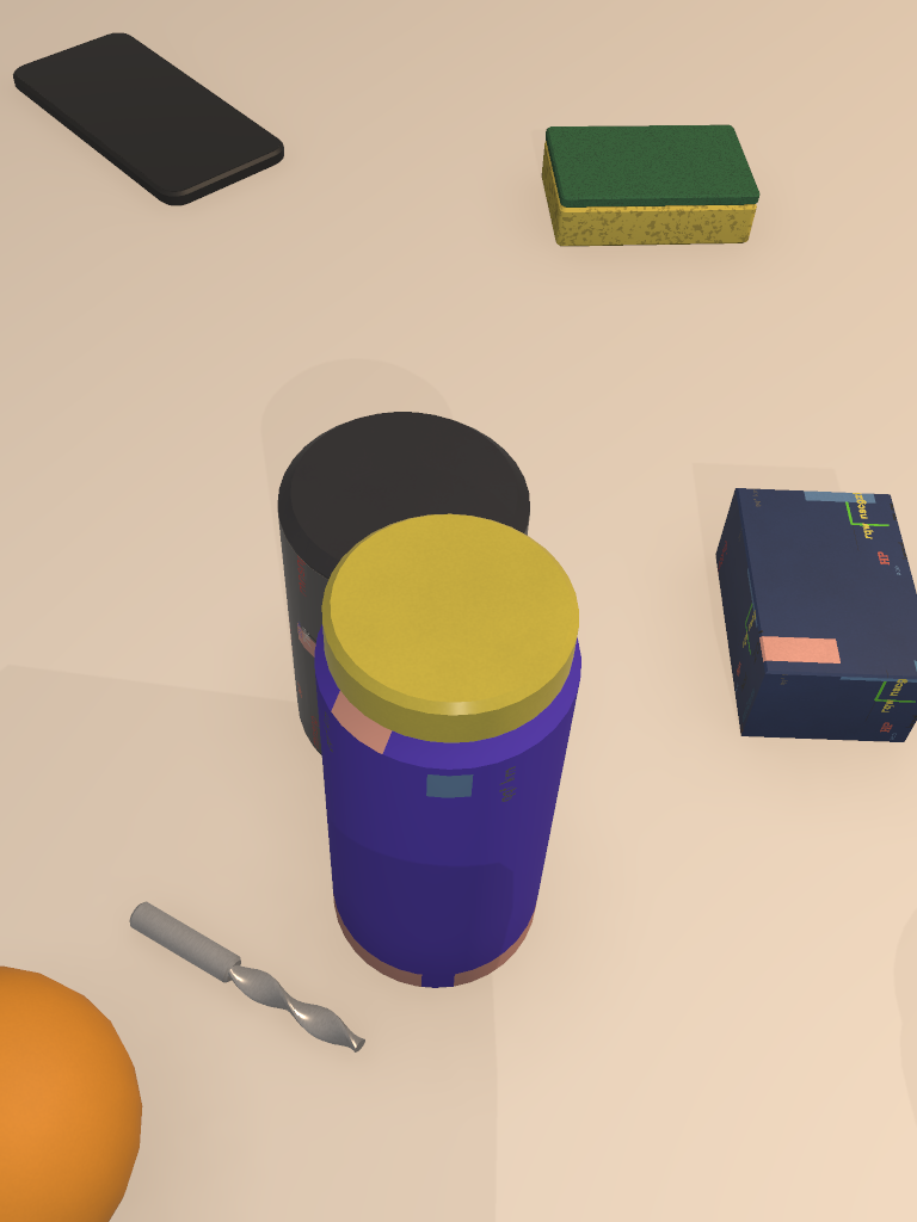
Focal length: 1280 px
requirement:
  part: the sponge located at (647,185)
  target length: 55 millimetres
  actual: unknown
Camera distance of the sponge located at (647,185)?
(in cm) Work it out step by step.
True size ≈ 10.3 cm
Edge pixels: (543, 187), (755, 183)
Size in pixels = √((755 - 543)² + (187 - 183)²) = 212 px
Depth = focal length × true size / size in pixels = 1280 × 10.3 / 212 = 62.2 cm
